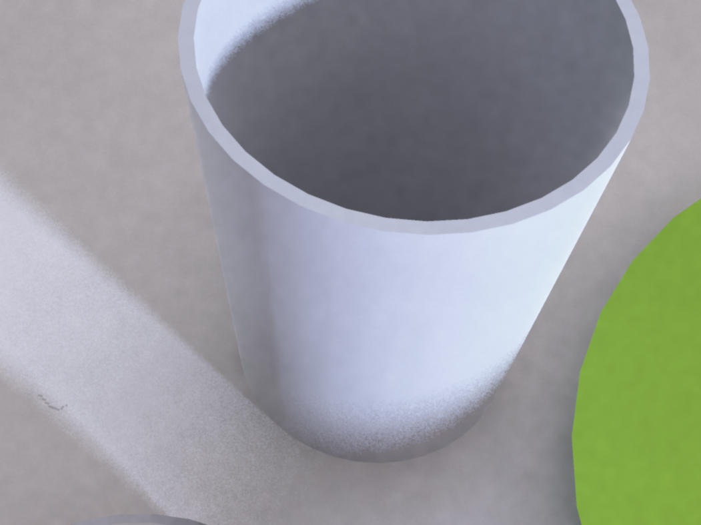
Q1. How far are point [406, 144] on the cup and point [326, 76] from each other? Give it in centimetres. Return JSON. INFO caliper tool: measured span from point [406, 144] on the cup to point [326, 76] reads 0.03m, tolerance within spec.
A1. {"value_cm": 3}

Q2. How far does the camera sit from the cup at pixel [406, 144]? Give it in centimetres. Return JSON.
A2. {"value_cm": 43.3}

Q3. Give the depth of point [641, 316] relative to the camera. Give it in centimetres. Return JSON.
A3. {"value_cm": 43.7}

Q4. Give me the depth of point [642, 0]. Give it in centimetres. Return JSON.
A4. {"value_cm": 51.5}

